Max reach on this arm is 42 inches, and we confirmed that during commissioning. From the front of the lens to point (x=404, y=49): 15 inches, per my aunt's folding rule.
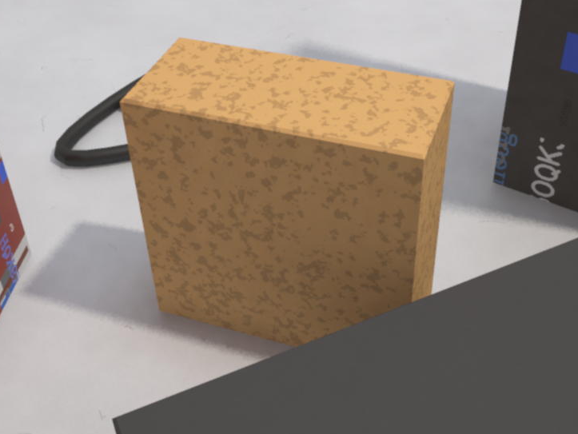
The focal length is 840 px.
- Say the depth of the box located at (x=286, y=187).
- Approximately 8.3 inches.
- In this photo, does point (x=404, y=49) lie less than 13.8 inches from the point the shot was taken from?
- No.
